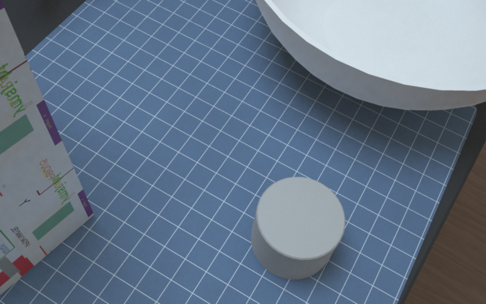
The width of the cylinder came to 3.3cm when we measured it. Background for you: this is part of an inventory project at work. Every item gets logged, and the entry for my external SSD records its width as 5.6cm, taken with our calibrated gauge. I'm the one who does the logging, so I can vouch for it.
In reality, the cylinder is 3.3cm wide.
